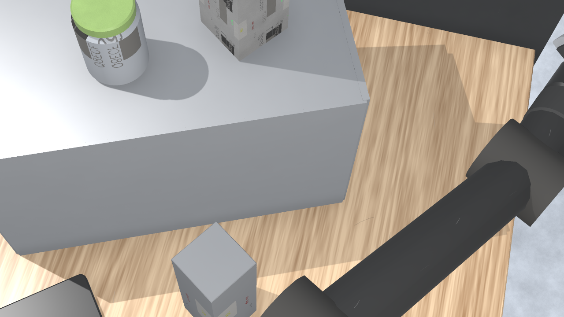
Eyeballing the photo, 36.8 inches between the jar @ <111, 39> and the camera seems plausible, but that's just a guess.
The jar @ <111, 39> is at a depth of 33.3 inches.
